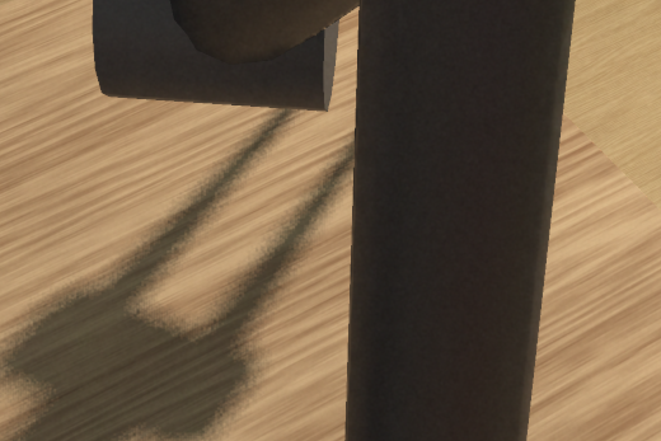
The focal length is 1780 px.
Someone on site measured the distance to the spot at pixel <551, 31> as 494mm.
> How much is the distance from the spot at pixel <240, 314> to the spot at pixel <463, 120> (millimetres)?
approximately 473mm
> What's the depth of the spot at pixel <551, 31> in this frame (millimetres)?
494mm
